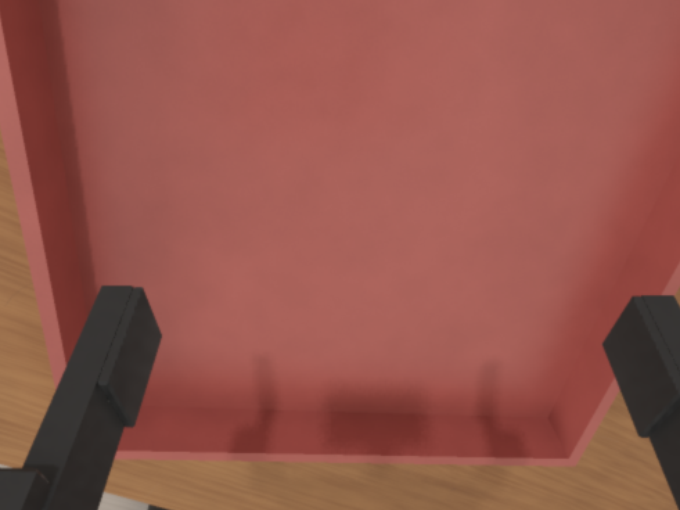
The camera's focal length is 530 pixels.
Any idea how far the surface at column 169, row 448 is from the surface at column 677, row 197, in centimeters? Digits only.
28.3

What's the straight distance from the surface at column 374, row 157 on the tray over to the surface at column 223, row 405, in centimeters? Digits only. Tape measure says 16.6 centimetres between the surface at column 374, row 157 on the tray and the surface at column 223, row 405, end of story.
16.6

